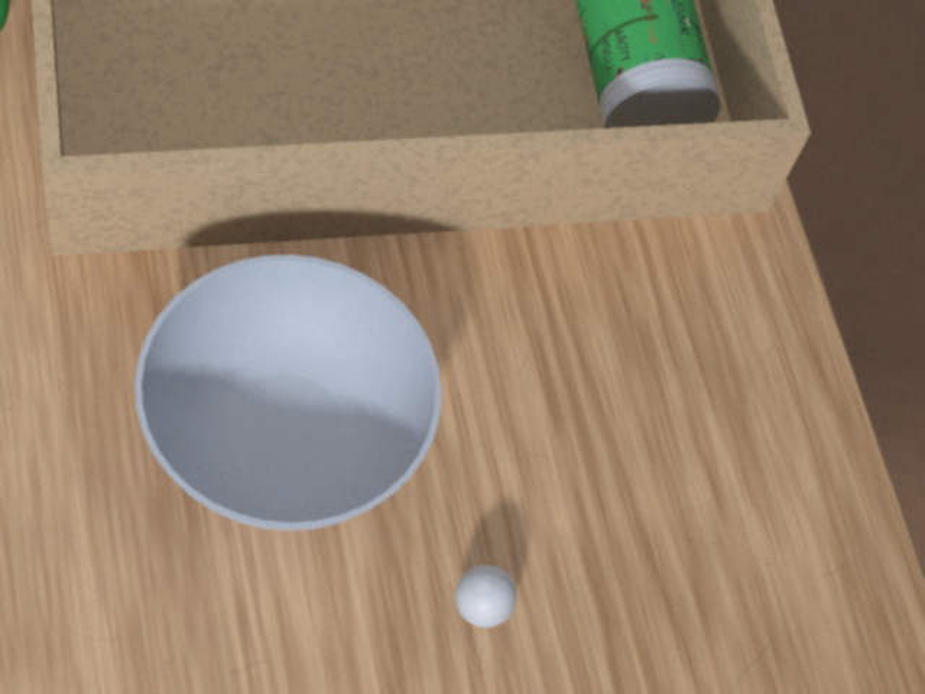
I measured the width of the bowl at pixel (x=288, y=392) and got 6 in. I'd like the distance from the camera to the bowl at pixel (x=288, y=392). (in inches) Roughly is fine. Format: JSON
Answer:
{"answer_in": 38}
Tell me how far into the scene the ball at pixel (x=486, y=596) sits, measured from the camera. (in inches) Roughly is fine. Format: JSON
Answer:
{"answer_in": 35}
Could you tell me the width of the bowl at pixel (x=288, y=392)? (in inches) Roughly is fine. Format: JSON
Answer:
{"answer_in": 6}
